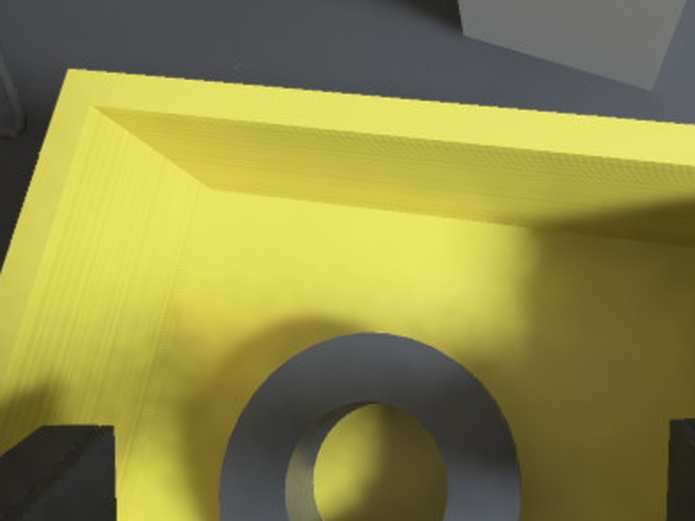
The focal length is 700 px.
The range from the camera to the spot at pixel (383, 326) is 165 mm.
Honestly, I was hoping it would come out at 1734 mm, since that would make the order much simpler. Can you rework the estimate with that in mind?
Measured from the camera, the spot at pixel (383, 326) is 165 mm away.
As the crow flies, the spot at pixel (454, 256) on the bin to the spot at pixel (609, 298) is 36 mm.
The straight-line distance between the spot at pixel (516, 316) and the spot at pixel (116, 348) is 86 mm.
